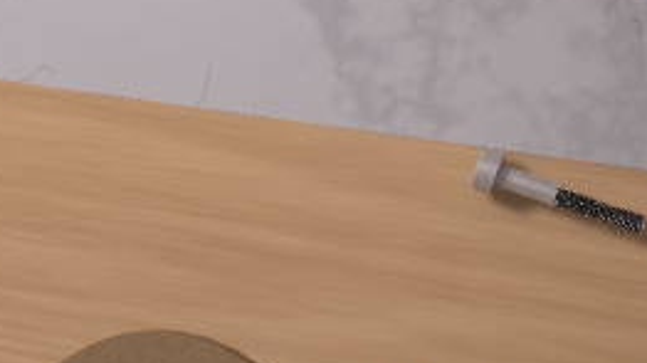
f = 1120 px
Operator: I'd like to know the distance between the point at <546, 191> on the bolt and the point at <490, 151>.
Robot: 18mm
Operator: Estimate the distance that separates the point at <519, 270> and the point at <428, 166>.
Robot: 36mm
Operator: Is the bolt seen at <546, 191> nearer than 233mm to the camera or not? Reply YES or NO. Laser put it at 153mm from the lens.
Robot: YES
